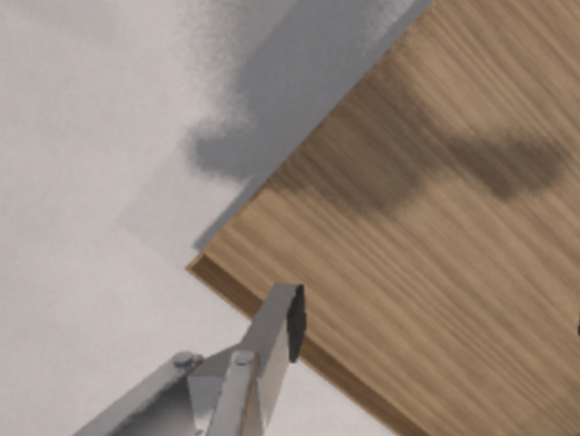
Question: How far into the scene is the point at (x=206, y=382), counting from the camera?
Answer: 0.129 m

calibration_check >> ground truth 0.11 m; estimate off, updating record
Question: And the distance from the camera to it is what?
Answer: 0.11 m

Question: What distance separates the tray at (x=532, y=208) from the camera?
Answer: 0.196 m

